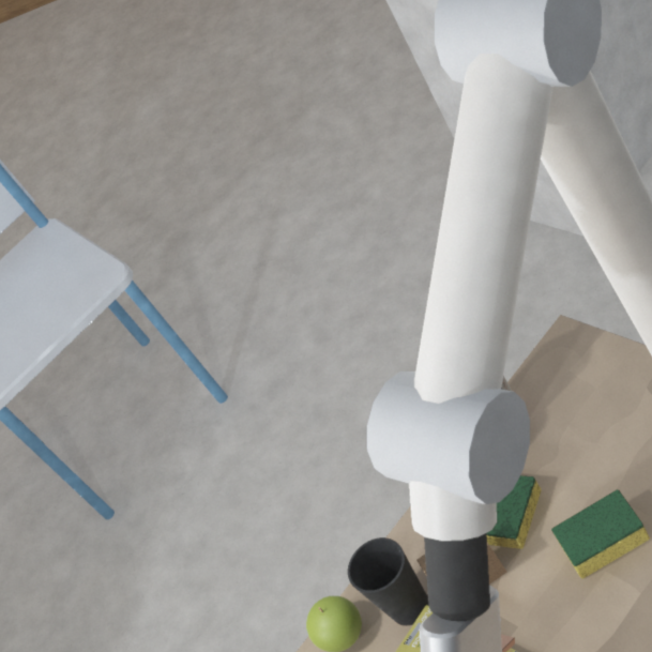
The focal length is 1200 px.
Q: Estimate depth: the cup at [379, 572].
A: 1.47 m
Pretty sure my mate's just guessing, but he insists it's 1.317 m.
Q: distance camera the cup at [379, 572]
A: 1.47 m
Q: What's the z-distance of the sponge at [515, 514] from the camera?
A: 1.467 m
